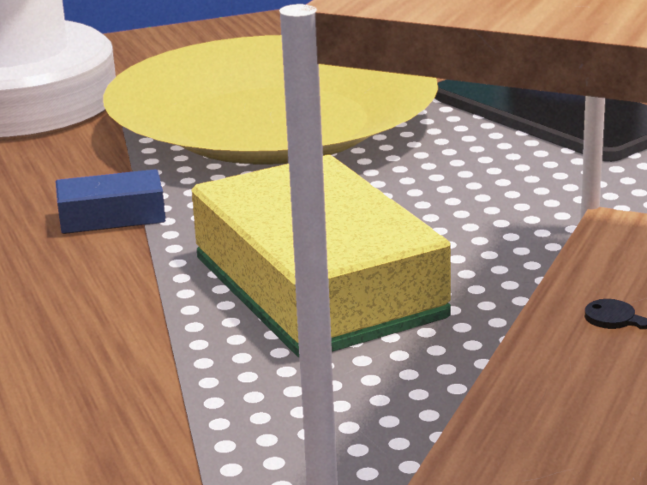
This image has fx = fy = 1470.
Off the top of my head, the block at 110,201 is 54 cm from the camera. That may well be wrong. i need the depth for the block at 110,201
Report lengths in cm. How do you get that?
True size ~ 4.9 cm
Endpoints: (57, 207), (163, 195)
Size in the image = sqrt((163 - 57)**2 + (207 - 195)**2) = 107 px
Depth = focal length * true size / size in the image = 1470 * 4.9 / 107 = 67.3 cm
